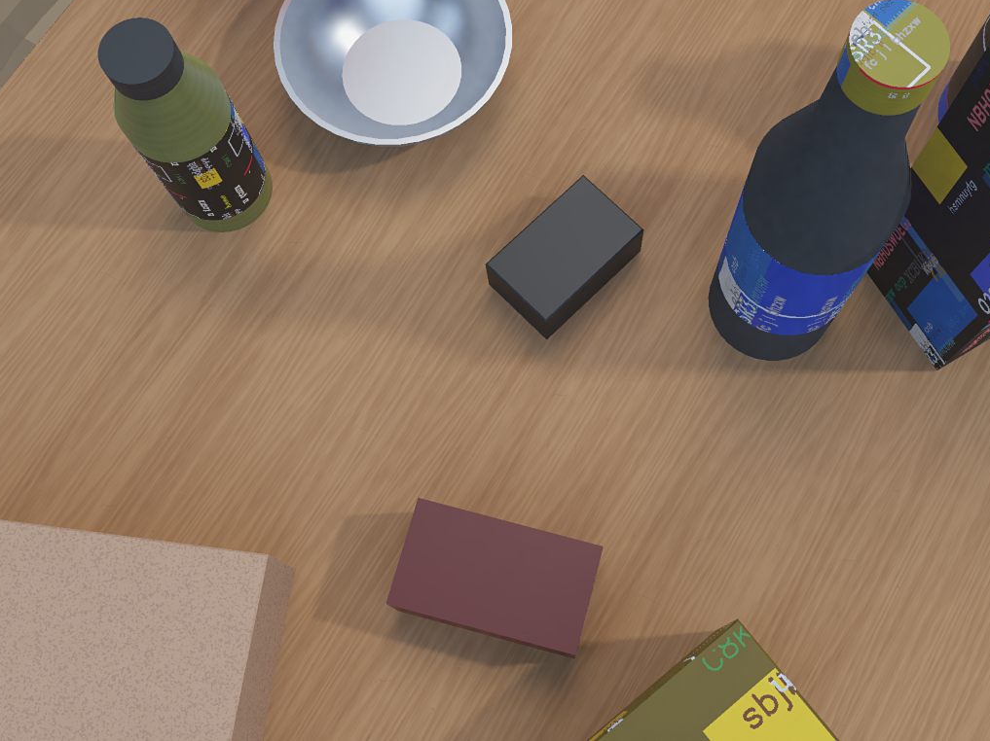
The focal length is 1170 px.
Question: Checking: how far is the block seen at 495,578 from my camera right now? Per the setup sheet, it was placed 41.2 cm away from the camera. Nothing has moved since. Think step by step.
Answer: Depth ≈ 41.2 cm (as stated)
Answer: 41.2 cm
